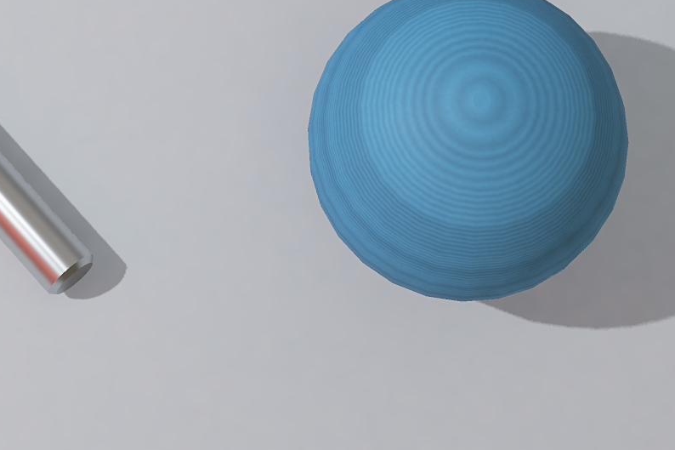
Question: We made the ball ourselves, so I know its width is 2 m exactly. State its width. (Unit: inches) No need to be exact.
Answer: I think there's been a mix-up: it looks like 2 in, not 2 m.

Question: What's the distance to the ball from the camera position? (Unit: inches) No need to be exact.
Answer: Approximately 11 in.

